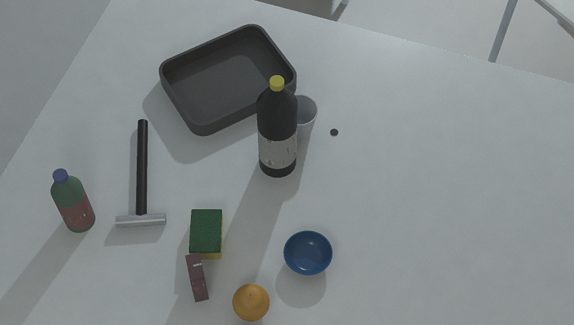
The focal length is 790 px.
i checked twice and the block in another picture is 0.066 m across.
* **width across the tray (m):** 0.3
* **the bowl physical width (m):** 0.1
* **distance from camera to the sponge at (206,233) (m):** 1.7
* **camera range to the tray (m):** 2
